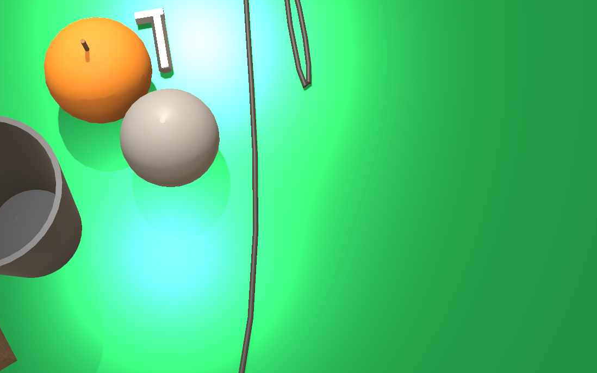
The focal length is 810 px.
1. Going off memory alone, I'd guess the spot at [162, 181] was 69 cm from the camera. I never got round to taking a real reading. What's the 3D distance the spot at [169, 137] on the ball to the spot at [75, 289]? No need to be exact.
About 11 cm
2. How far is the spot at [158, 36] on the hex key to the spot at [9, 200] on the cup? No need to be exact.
About 14 cm
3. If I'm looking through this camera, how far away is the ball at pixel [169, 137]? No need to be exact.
About 44 cm
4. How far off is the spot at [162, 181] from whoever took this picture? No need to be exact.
About 46 cm
